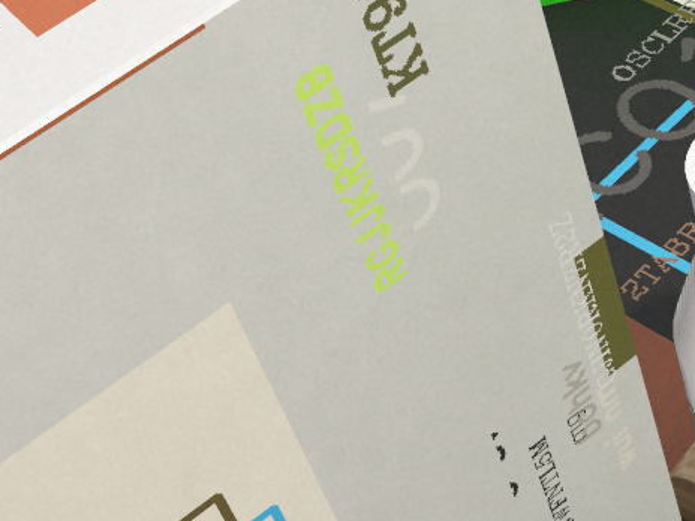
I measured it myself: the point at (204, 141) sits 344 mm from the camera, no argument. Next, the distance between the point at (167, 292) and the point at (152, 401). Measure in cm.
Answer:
about 2.4 centimeters
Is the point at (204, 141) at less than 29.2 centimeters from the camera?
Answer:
no
